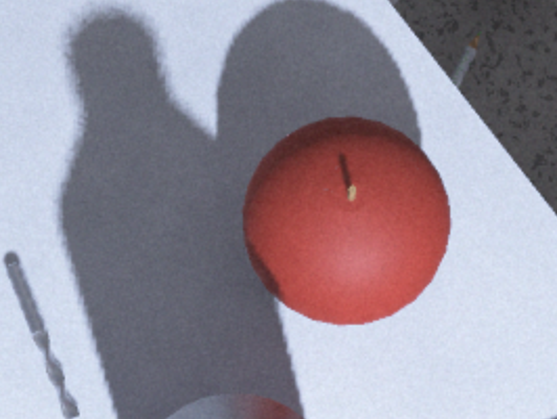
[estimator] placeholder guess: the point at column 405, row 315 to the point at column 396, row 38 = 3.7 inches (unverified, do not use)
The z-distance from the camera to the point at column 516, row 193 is 25.3 inches.
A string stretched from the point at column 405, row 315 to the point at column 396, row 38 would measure 4.3 inches.
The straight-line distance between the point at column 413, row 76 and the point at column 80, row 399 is 7 inches.
